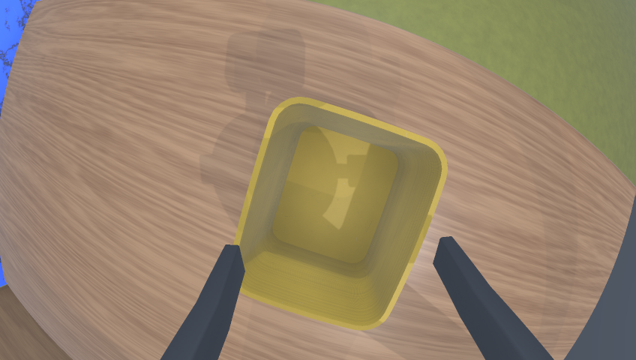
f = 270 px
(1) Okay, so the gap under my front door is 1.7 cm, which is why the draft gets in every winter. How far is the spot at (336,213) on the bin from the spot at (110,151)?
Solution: 24 cm
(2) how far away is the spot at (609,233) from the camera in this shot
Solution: 19 cm
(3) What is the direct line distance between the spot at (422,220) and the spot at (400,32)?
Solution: 16 cm
